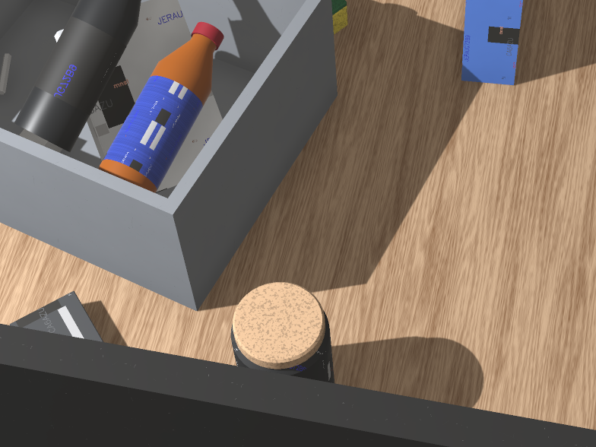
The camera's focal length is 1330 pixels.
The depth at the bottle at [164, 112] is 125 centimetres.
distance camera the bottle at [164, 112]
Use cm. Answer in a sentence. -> The distance from the camera to the bottle at [164, 112] is 125 centimetres.
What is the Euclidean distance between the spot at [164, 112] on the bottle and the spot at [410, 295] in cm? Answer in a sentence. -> The direct distance between the spot at [164, 112] on the bottle and the spot at [410, 295] works out to 29.7 centimetres.
